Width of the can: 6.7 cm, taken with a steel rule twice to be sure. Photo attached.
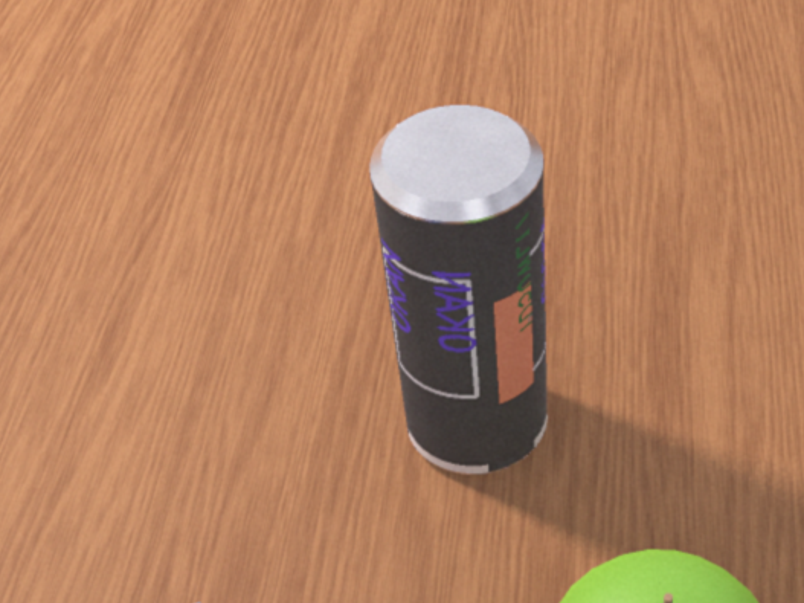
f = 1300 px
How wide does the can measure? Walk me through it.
Real size = 6.7 cm (given)
So the width is 6.7 cm.
